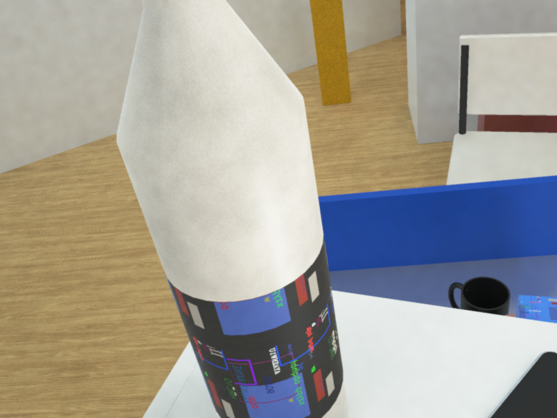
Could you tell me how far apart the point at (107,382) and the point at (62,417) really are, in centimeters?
about 17.9 centimetres
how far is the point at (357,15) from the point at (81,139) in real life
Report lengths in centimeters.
about 211.3 centimetres
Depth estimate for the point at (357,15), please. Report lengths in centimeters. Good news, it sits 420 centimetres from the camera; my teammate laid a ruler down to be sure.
420 centimetres
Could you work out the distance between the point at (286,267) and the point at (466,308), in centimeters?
about 75.4 centimetres
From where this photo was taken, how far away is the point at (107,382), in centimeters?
about 214 centimetres
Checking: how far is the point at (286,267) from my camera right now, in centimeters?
about 27.9 centimetres
